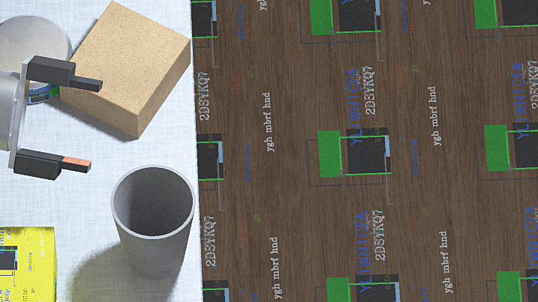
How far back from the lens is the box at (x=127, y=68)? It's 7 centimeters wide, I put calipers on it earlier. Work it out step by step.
Physical size: about 7.0 cm (from the question)
Opposite edges: (80, 46), (169, 91)
Size in pixels = sqrt((169 - 80)^2 + (91 - 46)^2) = 100 px
Focal length: about 4110 px
Depth = focal length * physical size / size in pixels = 4110 * 7.0 / 100 = 287.7 cm
